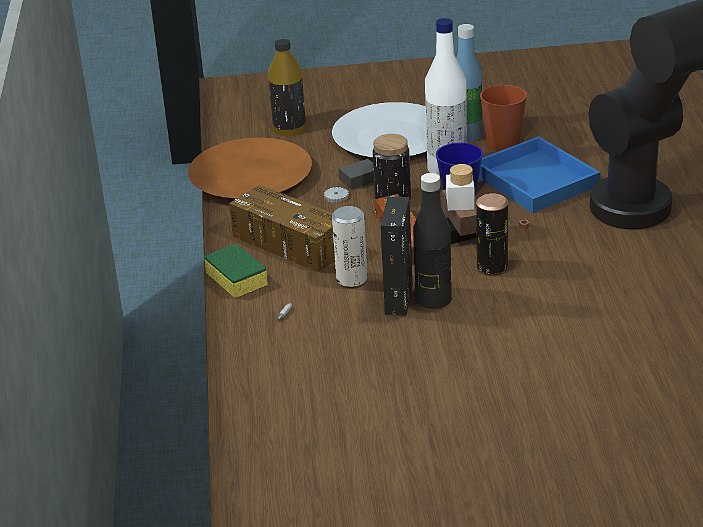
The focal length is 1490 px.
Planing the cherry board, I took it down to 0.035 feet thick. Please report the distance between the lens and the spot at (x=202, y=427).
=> 10.6 feet
